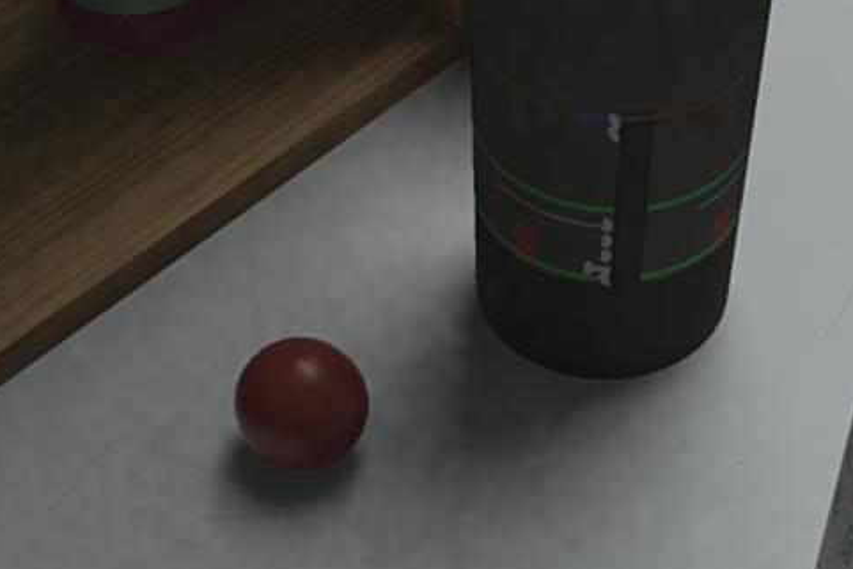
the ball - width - 4 cm
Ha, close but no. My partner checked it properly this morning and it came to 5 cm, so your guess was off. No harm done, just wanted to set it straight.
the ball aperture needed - 5 cm
